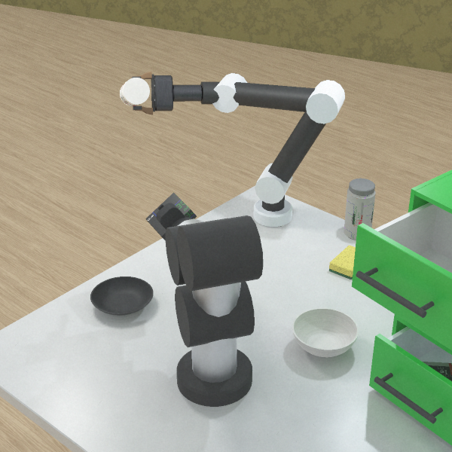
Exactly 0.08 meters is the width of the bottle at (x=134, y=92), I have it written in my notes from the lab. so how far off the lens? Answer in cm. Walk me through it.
Real size ≈ 8.0 cm (from the question)
Endpoints: (121, 98), (148, 85)
Size in pixels = sqrt((148 - 121)^2 + (98 - 85)^2) = 30 px
Focal length ≈ 840 px
Depth = focal length * real size / size in pixels = 840 * 8.0 / 30 = 224.0 cm
